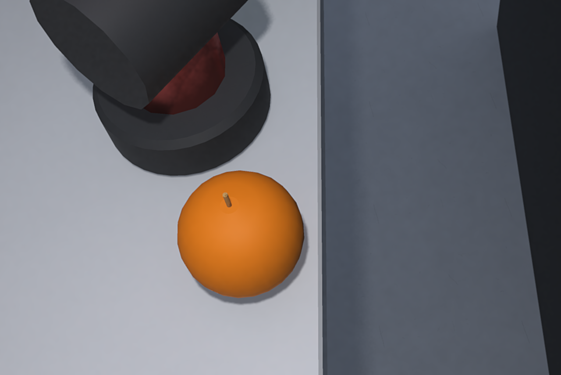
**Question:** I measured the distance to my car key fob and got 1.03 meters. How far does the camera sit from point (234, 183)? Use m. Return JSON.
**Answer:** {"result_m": 0.4}

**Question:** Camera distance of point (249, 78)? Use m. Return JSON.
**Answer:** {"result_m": 0.462}

